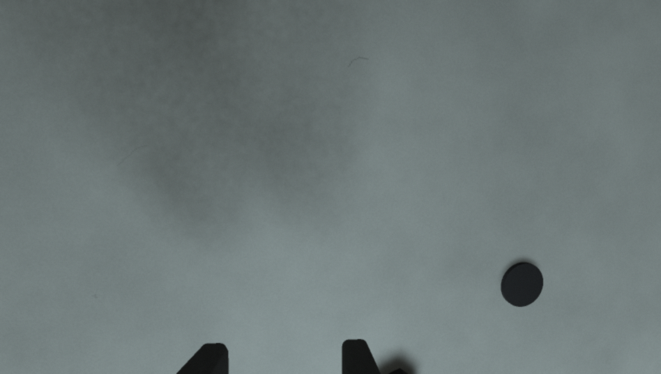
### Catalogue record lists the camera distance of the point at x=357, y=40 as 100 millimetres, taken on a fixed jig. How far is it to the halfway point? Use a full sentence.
That comes to 50 millimetres.

